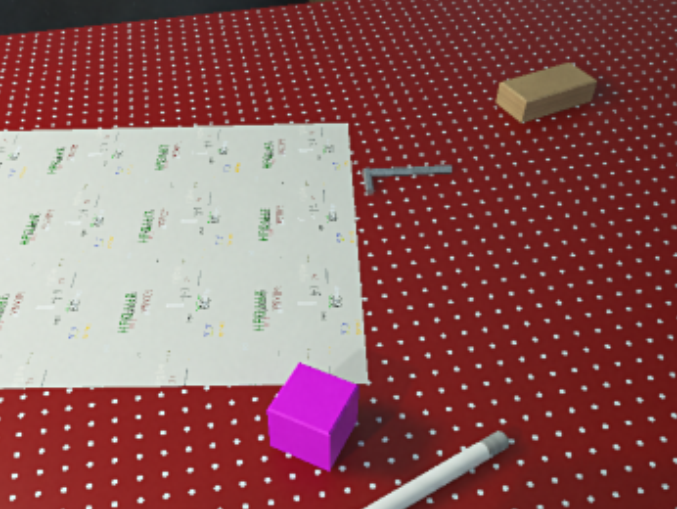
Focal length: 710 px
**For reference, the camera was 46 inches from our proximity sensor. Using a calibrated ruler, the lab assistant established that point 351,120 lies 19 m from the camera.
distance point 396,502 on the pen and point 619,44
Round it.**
16 inches

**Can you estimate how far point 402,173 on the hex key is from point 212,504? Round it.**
9 inches

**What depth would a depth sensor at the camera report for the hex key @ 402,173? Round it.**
17 inches

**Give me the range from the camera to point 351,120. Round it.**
I think there's been a mix-up: it looks like 19 inches, not 19 m.

